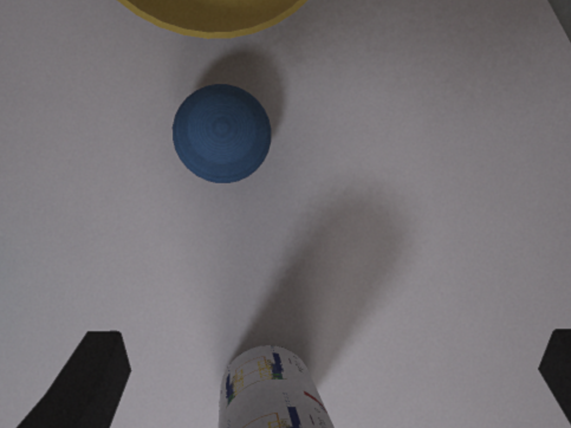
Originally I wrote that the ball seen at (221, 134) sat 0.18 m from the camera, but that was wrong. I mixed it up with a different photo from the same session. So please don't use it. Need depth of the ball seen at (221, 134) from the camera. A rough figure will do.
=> 0.21 m.
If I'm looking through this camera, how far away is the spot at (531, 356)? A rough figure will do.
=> 0.29 m.
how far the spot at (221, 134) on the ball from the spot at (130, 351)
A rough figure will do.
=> 0.14 m.
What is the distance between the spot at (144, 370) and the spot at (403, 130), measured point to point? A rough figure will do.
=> 0.2 m.
